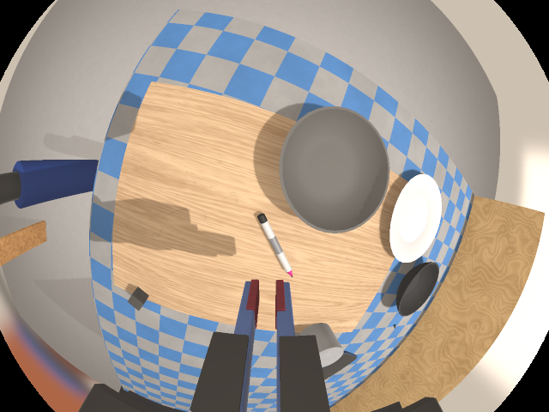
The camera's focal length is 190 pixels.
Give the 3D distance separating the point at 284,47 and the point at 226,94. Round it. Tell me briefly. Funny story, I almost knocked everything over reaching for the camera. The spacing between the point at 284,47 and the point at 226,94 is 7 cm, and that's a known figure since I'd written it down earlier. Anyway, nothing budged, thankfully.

That's given as 7 cm.

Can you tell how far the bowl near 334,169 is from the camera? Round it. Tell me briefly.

The depth is 15 cm.

